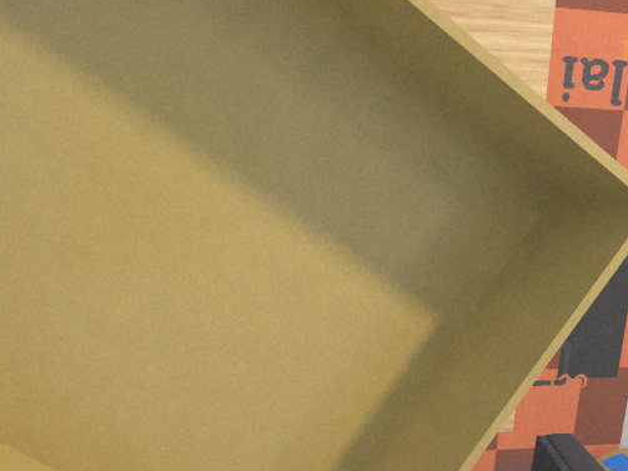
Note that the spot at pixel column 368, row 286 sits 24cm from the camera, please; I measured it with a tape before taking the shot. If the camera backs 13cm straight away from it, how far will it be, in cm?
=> 37cm.
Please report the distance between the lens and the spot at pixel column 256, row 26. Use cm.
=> 21.1cm.
